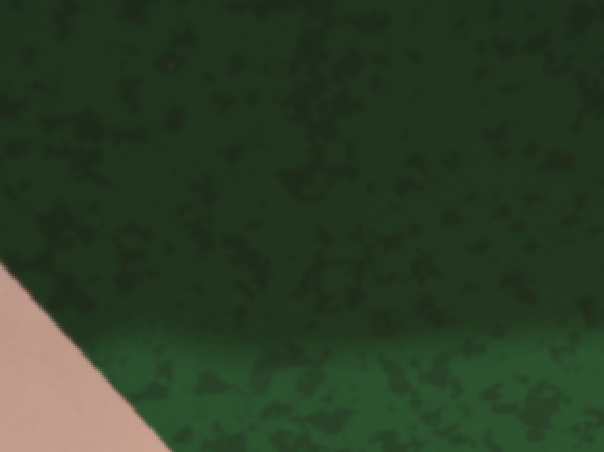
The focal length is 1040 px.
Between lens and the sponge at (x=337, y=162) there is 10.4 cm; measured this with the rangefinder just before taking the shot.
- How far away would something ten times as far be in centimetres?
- 104 cm
